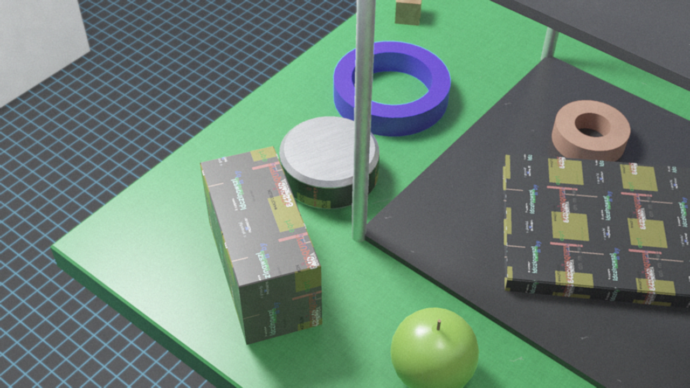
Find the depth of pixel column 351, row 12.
Close to 227.4 cm.
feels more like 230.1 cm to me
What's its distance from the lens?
About 227.4 cm from the camera.
